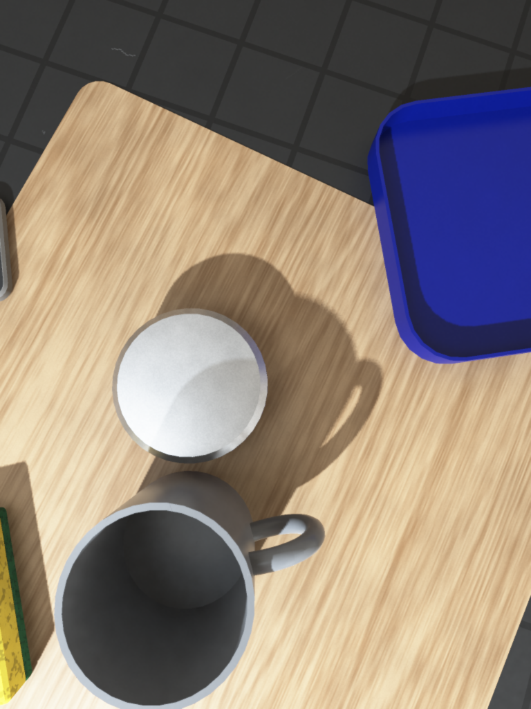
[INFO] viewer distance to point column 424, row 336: 10.7 in.
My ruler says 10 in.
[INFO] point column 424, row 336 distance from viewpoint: 10 in.
